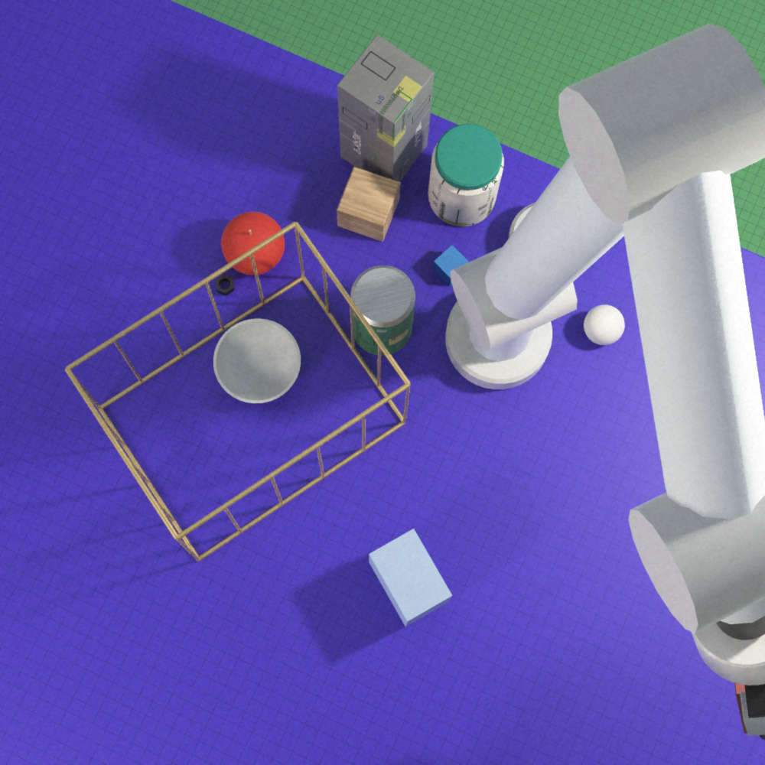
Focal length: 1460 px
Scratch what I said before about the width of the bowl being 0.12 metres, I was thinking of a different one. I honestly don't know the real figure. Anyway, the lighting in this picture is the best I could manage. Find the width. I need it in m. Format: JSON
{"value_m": 0.09}
